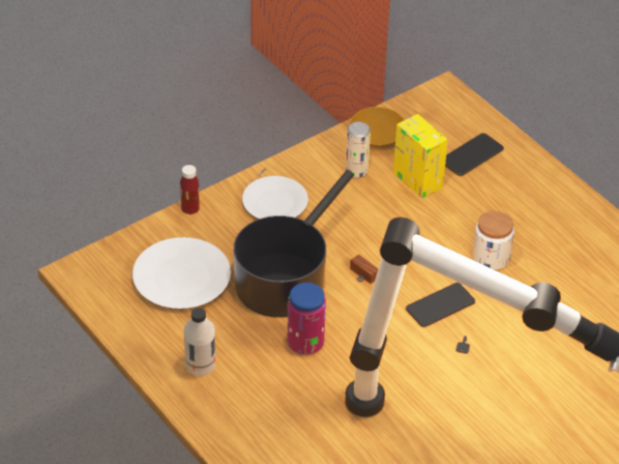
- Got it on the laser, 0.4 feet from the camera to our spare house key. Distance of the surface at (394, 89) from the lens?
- The surface at (394, 89) has a depth from the camera of 18.9 feet.
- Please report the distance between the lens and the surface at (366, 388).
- The distance from the camera to the surface at (366, 388) is 11.7 feet.
